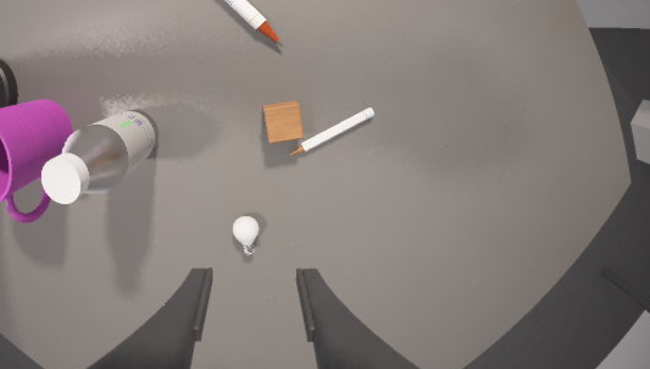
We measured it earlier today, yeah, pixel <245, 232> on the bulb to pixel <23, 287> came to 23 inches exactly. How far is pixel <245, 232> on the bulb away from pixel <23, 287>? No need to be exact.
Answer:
23 inches
